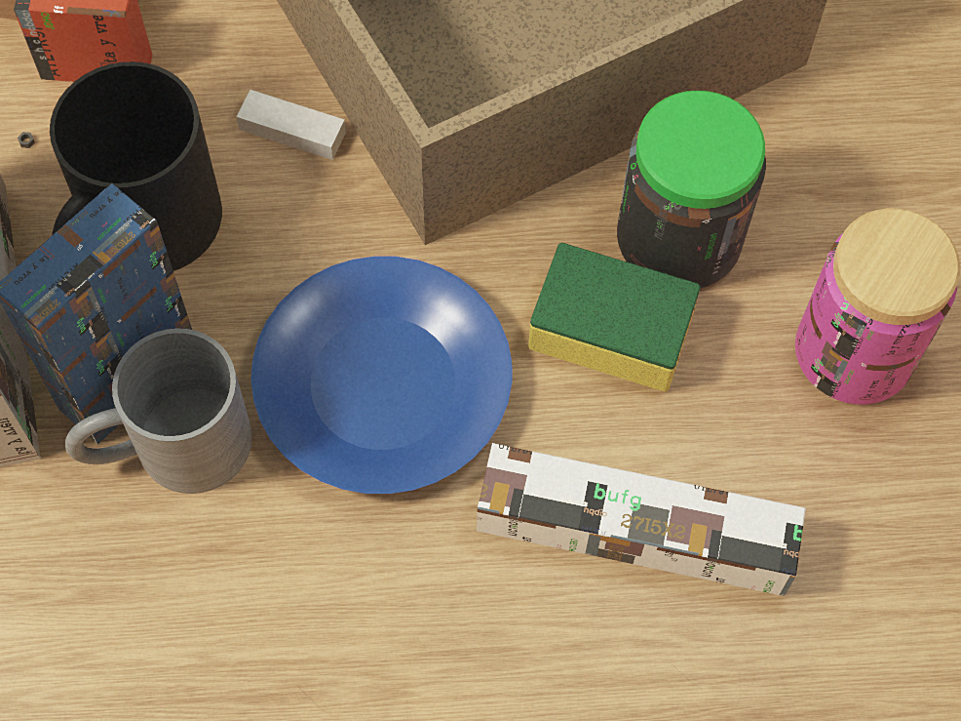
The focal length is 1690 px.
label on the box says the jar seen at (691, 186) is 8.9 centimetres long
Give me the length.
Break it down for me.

Real span ≈ 8.9 cm (your figure)
There's nothing to calculate: the length is 8.9 cm.
